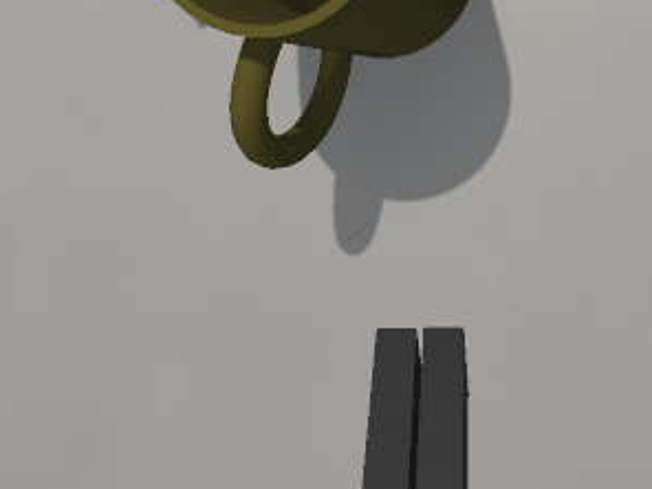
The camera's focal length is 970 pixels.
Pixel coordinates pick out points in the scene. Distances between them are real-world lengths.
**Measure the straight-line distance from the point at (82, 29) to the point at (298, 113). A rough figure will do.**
4 inches

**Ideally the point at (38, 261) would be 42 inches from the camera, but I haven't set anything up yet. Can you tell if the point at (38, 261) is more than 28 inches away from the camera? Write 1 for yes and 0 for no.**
0

